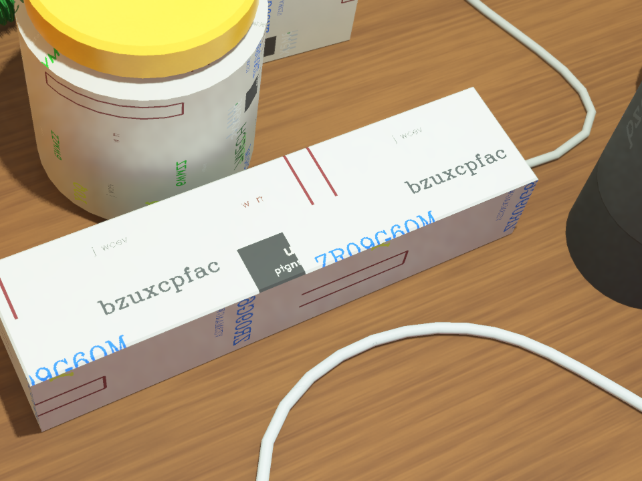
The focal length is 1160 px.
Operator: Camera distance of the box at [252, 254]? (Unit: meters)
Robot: It's about 0.389 m away.
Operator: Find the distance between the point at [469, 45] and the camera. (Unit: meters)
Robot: I'd say 0.499 m.
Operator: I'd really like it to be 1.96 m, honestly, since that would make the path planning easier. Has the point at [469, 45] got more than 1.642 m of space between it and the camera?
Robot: no
